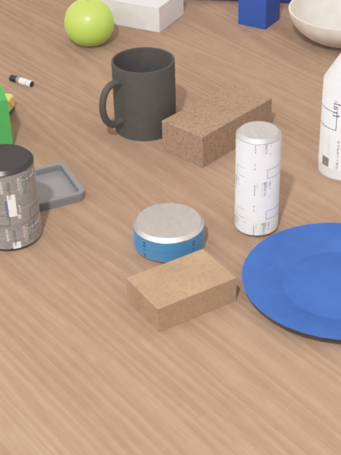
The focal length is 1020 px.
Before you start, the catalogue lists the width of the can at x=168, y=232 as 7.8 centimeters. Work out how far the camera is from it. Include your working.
Physical span ≈ 7.8 cm (given)
Edge pixels: (133, 233), (204, 233)
Span in pixels = 204 − 133 = 71 px
Distance from the camera = focal length × physical span ÷ span in pixels = 1020 × 7.8 ÷ 71 = 112.1 cm
